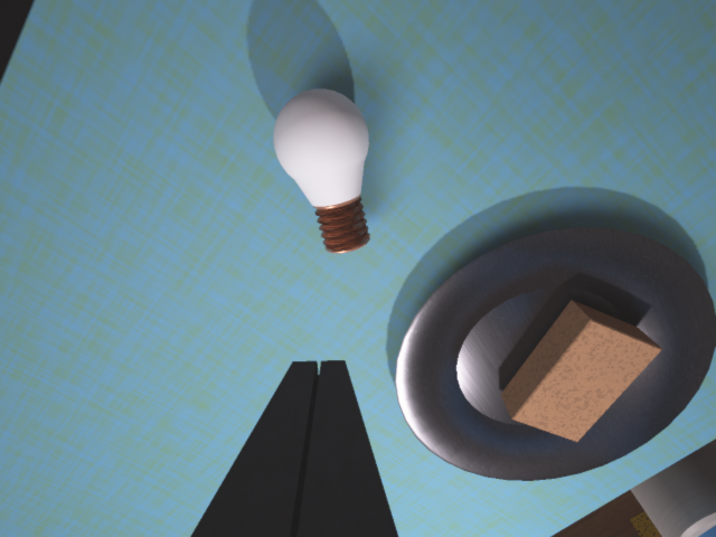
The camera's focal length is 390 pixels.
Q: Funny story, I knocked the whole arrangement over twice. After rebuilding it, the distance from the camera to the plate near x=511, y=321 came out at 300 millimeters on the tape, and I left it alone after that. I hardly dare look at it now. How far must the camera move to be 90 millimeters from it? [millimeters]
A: 210 millimeters.
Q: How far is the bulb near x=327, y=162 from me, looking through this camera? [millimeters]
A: 205 millimeters.
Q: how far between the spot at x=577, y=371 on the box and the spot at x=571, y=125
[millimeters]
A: 170 millimeters.
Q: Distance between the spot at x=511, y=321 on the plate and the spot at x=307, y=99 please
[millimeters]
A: 217 millimeters.
